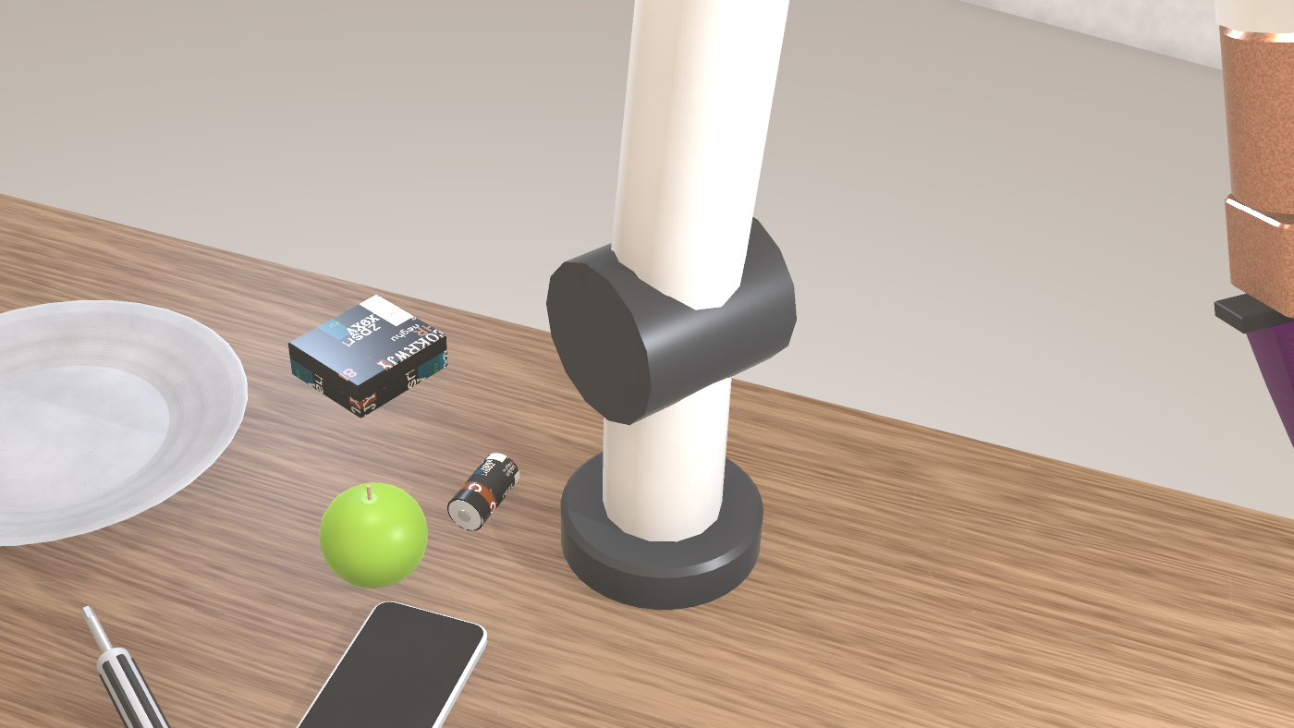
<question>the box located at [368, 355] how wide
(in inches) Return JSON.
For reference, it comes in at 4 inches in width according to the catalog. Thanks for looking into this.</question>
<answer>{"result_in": 4}</answer>
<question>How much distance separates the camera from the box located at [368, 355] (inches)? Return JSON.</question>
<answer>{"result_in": 48}</answer>
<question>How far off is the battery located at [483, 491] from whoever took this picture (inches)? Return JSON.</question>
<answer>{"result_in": 44}</answer>
